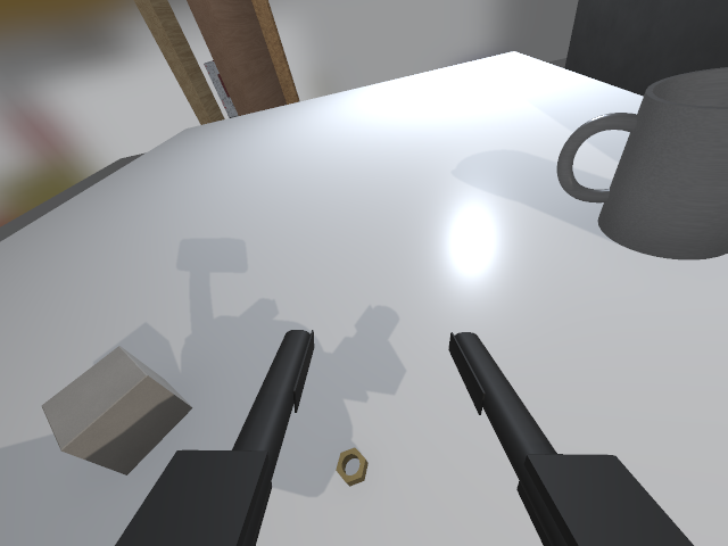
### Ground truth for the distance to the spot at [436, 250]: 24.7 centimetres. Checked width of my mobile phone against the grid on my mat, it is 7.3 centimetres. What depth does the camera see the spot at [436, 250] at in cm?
24.7 centimetres

